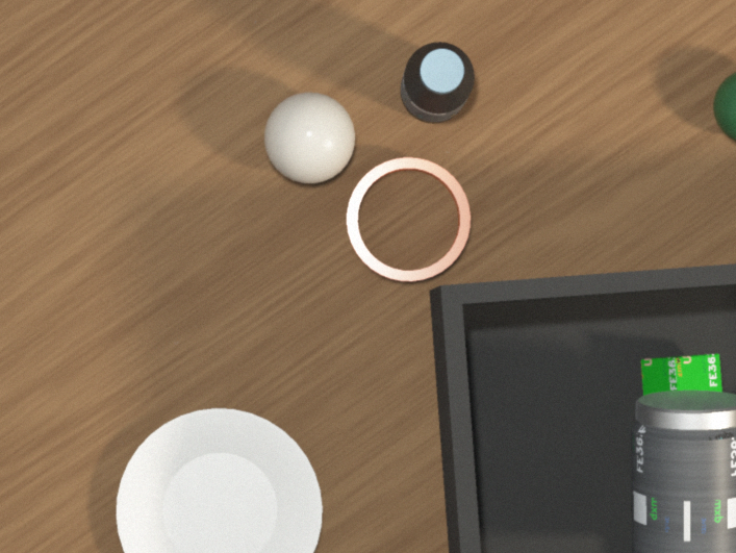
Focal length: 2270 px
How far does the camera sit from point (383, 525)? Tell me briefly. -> That's 169 cm.
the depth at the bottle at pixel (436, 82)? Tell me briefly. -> The bottle at pixel (436, 82) sits about 158 cm away.
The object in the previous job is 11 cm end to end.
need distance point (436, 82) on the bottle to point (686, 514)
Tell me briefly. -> Around 34 cm, point to point.
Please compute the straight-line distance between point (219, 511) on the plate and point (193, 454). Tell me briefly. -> It's about 5 cm.
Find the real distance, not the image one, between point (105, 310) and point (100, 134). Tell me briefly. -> Approximately 13 cm.
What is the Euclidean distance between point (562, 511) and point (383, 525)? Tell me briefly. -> ~13 cm
